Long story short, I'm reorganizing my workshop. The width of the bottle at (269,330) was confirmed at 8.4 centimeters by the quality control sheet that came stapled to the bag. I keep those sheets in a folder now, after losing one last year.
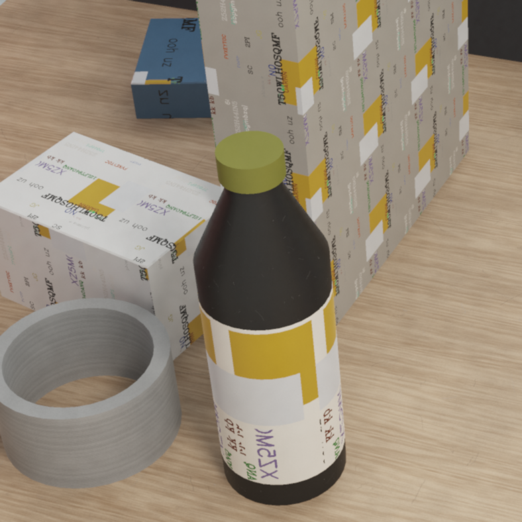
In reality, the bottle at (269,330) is 8.4 centimeters wide.
